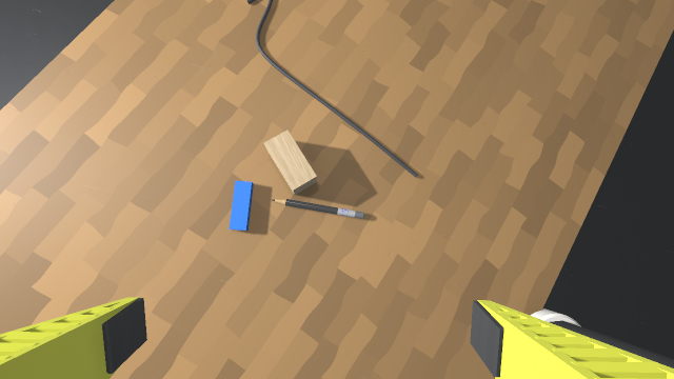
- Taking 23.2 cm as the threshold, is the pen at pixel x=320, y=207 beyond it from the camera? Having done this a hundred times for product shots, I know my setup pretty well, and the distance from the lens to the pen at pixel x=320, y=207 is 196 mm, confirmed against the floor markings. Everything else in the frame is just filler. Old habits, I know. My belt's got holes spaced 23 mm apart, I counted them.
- no
